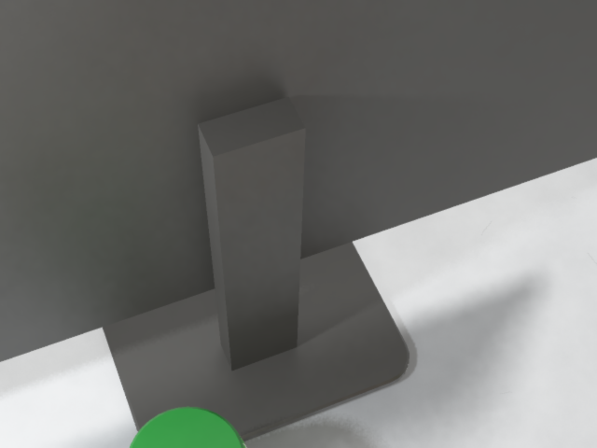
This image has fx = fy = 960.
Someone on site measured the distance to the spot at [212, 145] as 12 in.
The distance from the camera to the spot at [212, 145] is 12 in.
